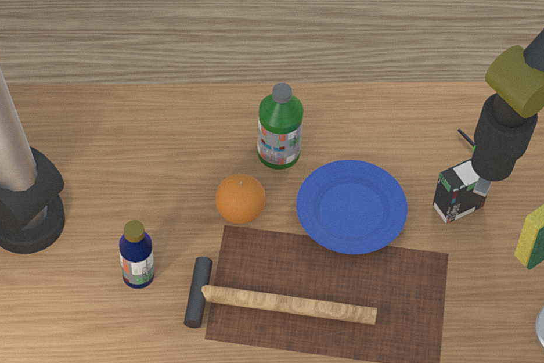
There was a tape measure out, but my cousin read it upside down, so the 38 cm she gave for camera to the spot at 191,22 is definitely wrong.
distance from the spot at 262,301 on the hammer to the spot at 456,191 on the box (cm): 34
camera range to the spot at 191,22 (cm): 367
